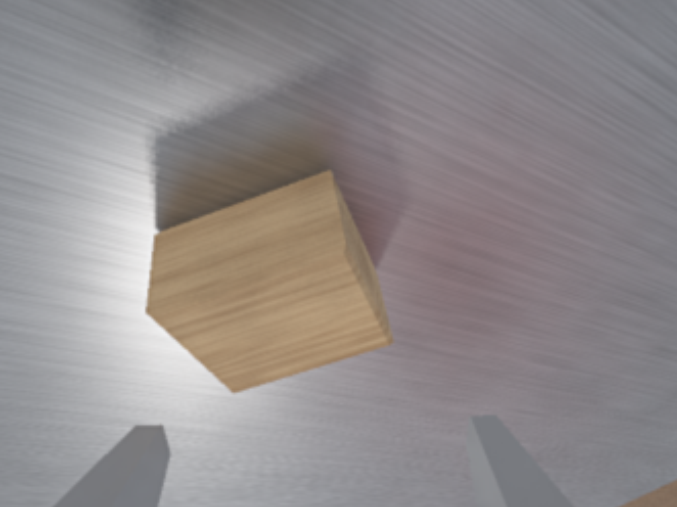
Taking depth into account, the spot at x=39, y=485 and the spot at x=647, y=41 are 0.32 meters apart.
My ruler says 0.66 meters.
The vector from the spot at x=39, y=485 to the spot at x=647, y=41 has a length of 0.66 meters.
